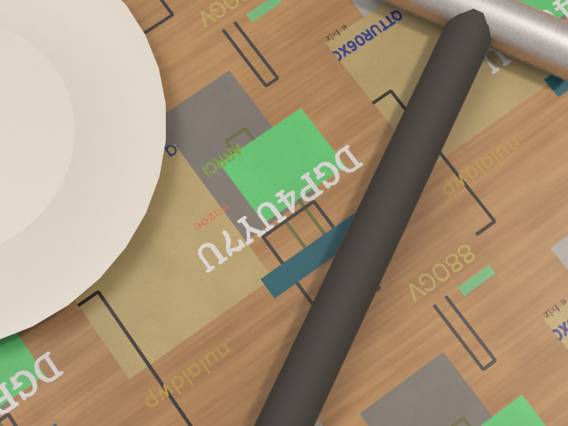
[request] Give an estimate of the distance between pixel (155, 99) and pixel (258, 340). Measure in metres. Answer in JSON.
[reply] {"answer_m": 0.129}
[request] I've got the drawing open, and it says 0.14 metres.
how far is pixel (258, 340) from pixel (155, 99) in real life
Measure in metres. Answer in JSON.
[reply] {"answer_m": 0.14}
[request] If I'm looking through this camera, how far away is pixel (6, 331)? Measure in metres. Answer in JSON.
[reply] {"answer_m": 0.561}
